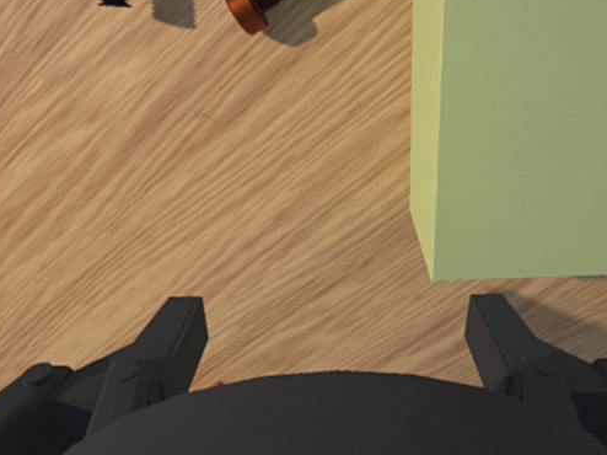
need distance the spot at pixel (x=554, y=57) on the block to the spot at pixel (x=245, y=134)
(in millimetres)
Roughly 107 mm.
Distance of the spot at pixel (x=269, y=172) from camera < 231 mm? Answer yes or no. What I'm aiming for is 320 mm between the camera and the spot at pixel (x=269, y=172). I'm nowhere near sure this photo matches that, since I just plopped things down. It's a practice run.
Yes.
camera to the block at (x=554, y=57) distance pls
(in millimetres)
Roughly 92 mm.
